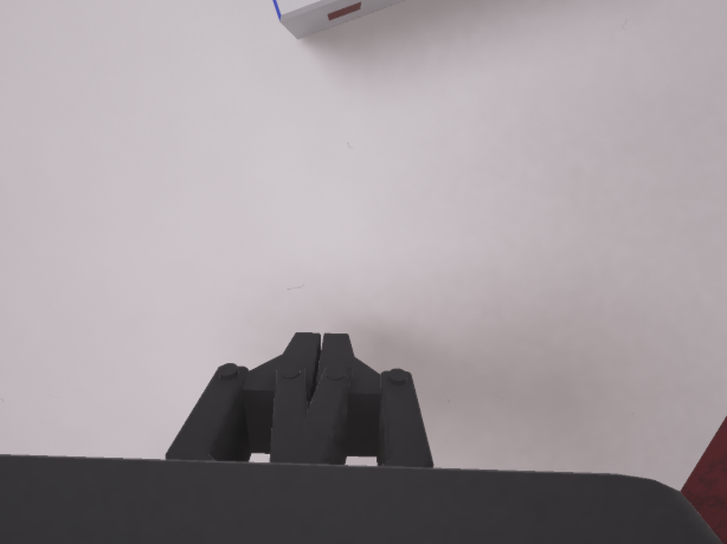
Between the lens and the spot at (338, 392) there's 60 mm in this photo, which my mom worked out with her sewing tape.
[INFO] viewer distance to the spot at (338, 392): 60 mm
